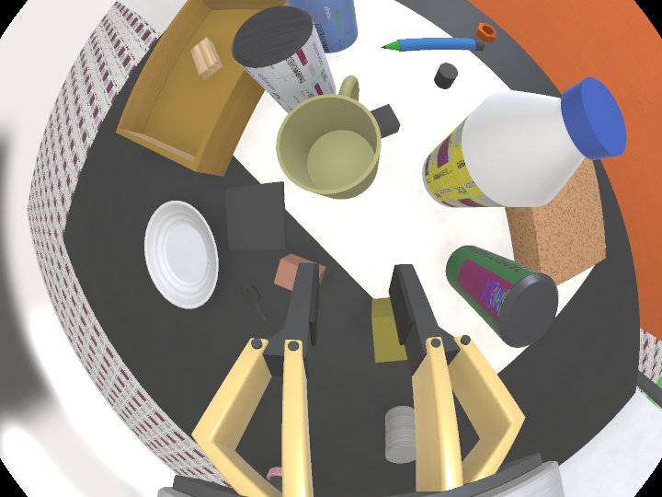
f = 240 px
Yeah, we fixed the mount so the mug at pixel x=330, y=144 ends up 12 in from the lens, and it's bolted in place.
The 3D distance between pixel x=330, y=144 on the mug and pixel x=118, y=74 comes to 126.5 in.
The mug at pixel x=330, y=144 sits 12 in from the camera.
